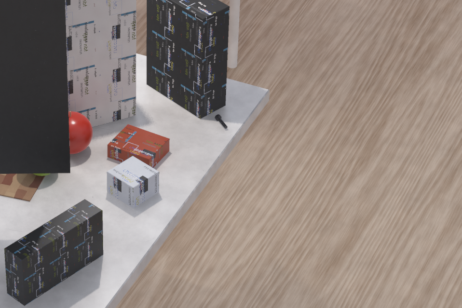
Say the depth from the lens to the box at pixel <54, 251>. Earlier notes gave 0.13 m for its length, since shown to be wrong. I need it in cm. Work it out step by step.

True size: about 18.0 cm
Edges: (6, 282), (102, 220)
Apparent size = sqrt((102 - 6)^2 + (282 - 220)^2) = 114 px
Focal length: about 1550 px
Depth = focal length * true size / apparent size = 1550 * 18.0 / 114 = 244.7 cm
